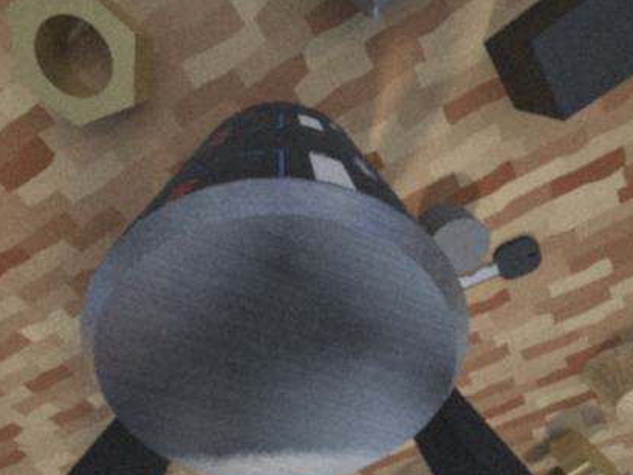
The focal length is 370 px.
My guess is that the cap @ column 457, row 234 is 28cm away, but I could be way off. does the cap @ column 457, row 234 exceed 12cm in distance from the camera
yes
